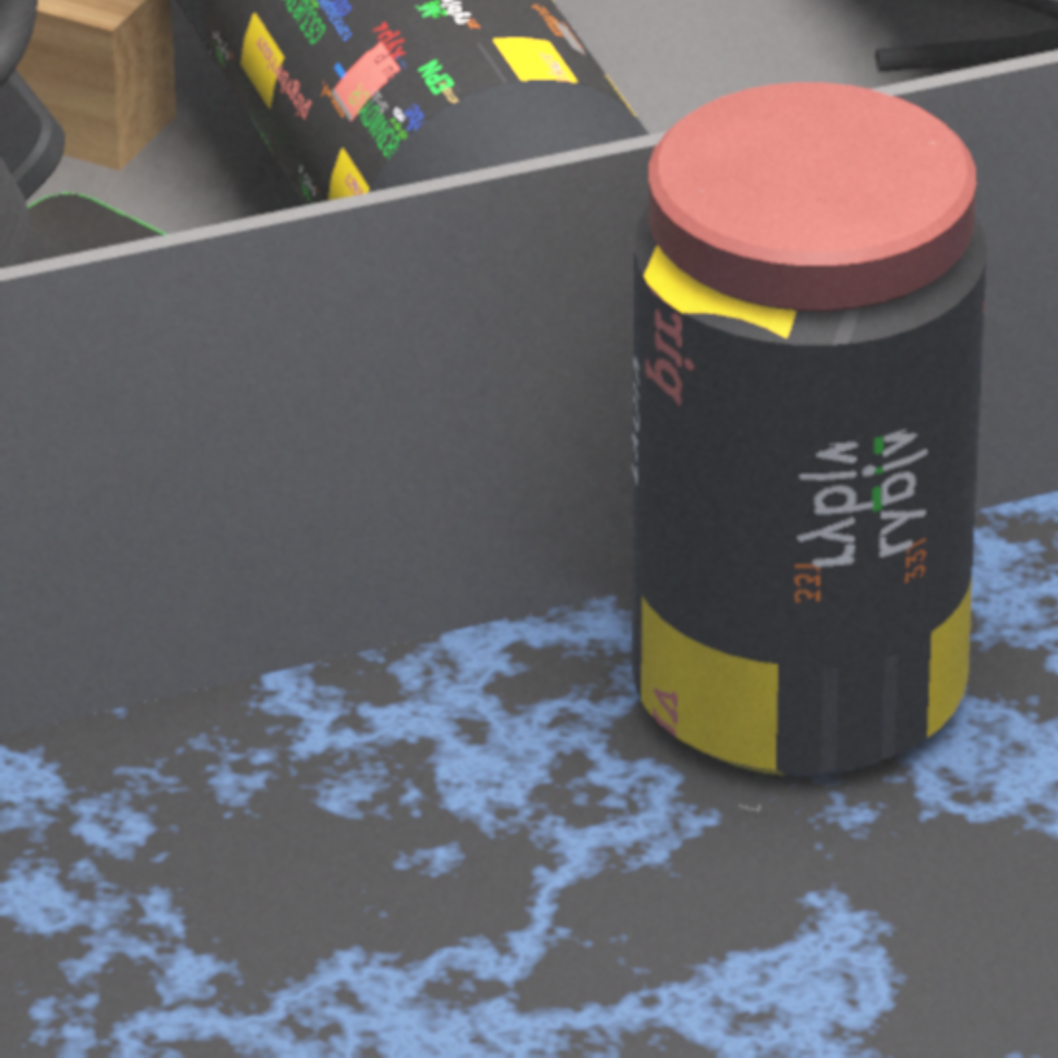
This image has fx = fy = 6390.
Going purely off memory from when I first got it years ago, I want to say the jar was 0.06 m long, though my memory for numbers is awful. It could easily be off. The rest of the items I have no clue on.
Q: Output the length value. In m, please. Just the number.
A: 0.15
